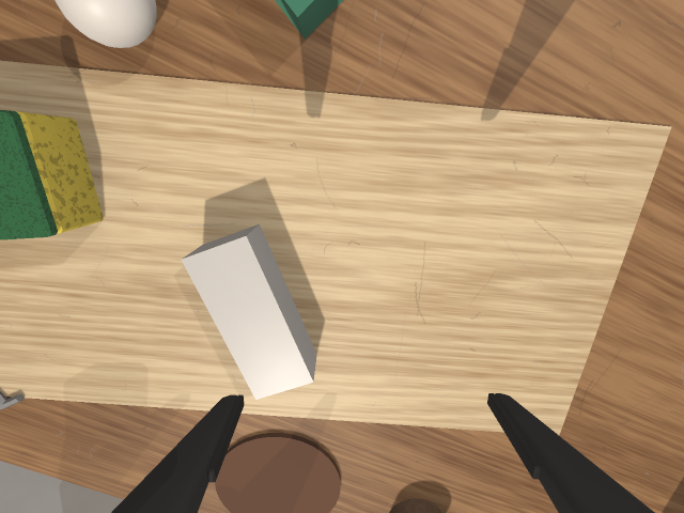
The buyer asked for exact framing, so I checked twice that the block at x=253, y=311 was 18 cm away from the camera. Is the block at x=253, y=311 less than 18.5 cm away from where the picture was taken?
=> yes
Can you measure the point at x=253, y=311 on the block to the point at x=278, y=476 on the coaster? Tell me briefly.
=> Straight line: 15.2 cm.
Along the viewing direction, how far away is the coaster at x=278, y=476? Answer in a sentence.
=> The depth is 25 cm.
